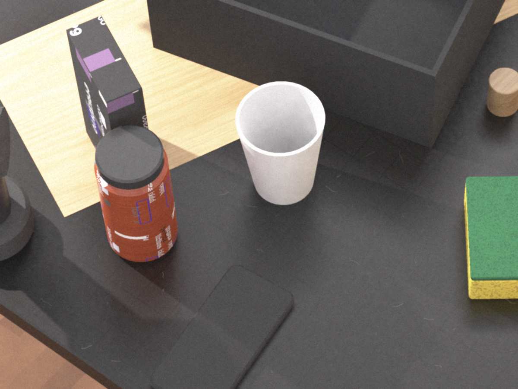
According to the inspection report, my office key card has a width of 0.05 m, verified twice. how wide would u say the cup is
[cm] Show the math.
Distance ~ 194.2 cm
Endpoints: (244, 154), (323, 130)
Size in pixels = sqrt((323 - 244)**2 + (154 - 130)**2) = 83 px
Focal length ~ 2120 px
Real size = distance * size in pixels / focal length = 194.2 * 83 / 2120 = 7.6 cm
